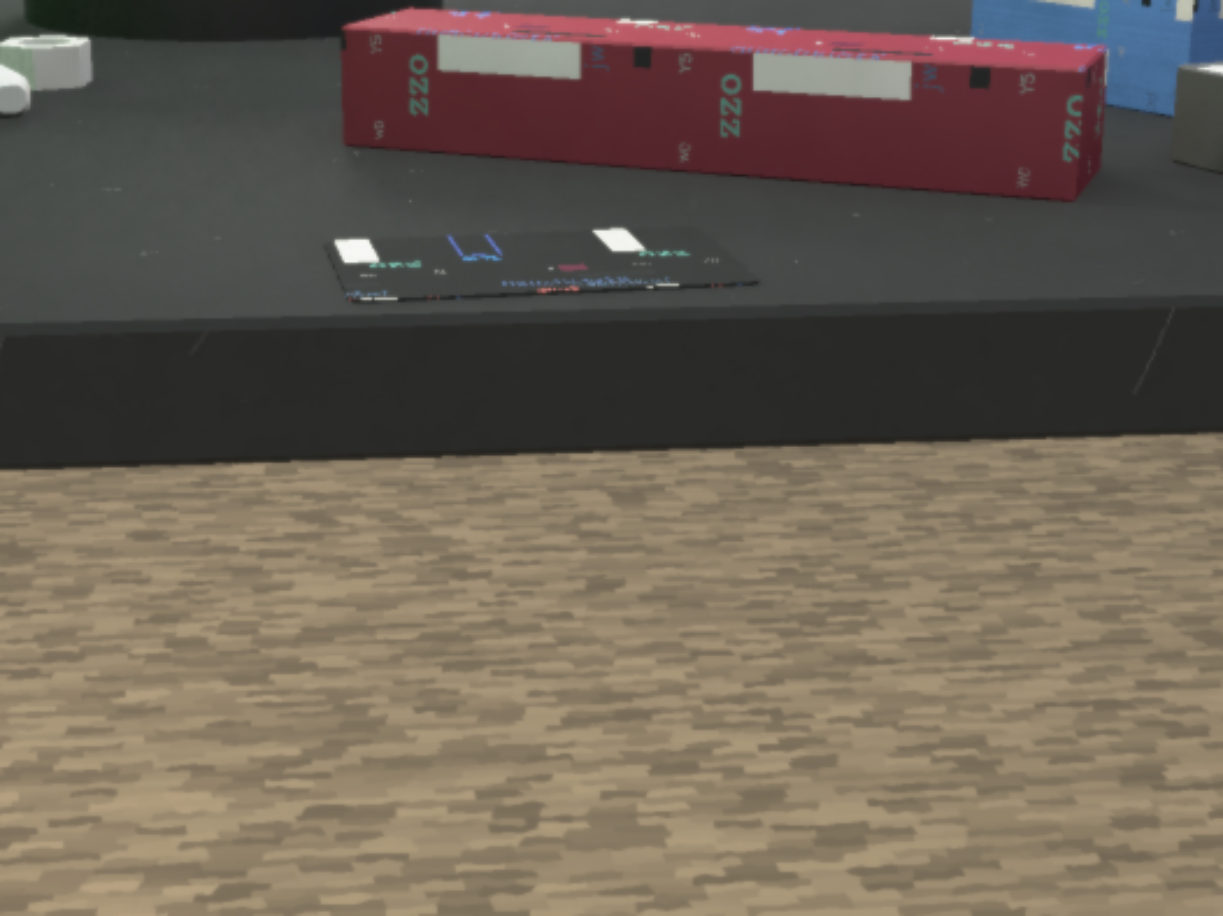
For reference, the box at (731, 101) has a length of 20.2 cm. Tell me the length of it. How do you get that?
True size = 20.2 cm, as given
There's nothing to calculate: the length is 20.2 cm.
